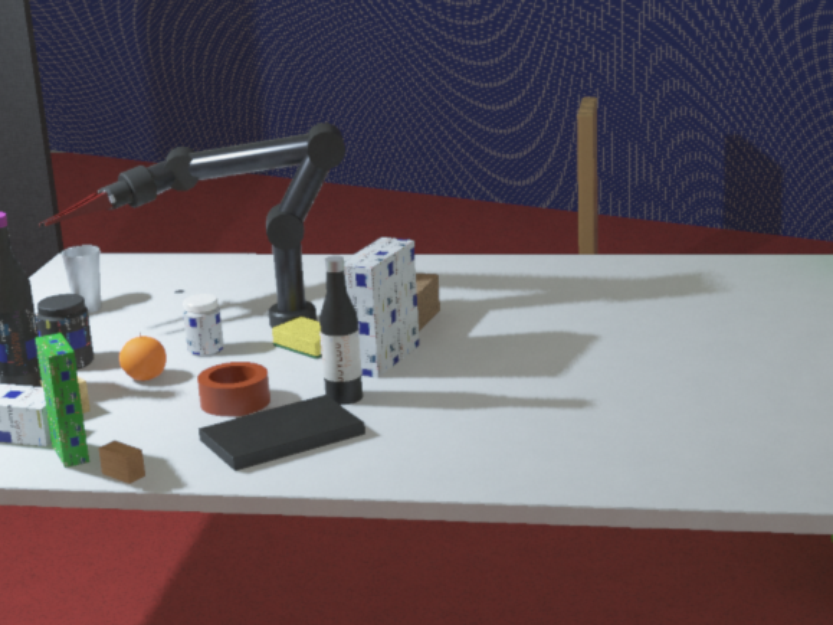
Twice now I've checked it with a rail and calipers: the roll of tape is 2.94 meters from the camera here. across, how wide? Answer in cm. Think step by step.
Distance ≈ 294.0 cm (your figure)
Endpoints: (199, 388), (269, 388)
Apparent size = 269 − 199 = 70 px
Focal length ≈ 1500 px
True size = distance × apparent size / focal length = 294.0 × 70 / 1500 = 13.7 cm
